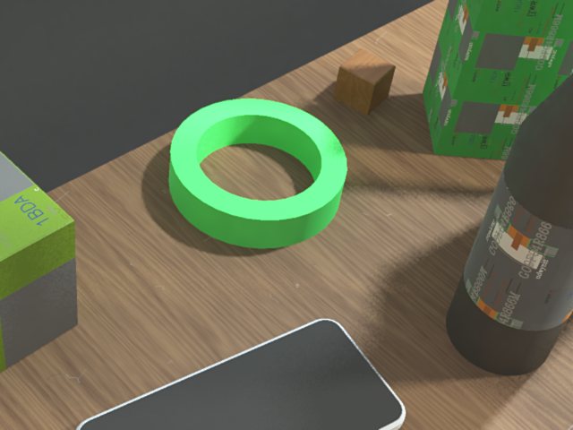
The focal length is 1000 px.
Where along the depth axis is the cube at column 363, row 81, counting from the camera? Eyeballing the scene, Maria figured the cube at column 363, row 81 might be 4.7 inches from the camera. 26.1 inches from the camera.
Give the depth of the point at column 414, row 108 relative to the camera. About 27.2 inches from the camera.
